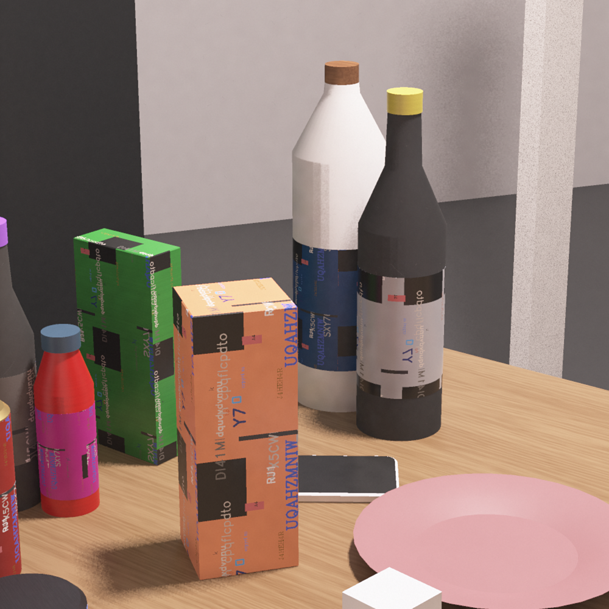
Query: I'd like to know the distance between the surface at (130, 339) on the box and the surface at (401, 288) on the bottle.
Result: 23.1 centimetres
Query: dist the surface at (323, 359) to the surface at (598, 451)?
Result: 25.7 centimetres
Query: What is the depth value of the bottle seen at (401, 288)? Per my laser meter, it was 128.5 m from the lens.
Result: Roughly 128.5 centimetres. The 128.5 m figure must have the wrong number or unit.
